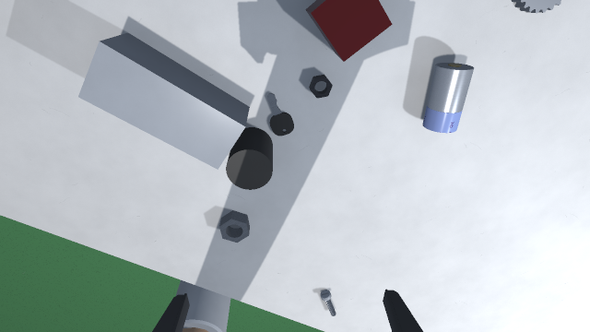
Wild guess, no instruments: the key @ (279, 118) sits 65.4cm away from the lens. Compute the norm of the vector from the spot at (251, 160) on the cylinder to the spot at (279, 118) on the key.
6.1cm
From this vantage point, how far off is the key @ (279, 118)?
32.5cm
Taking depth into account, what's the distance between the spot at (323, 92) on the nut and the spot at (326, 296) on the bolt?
29.2cm
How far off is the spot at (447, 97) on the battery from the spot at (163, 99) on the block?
25.2cm
